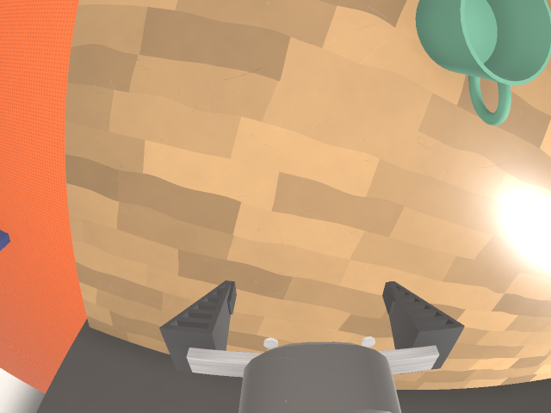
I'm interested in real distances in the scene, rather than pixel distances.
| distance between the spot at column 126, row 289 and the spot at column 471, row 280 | 17.2 inches |
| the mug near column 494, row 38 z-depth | 7.7 inches |
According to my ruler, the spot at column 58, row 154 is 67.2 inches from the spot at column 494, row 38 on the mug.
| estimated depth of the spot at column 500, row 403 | 17.5 inches |
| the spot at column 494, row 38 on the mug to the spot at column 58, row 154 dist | 67.2 inches |
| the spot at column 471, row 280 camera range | 13.2 inches |
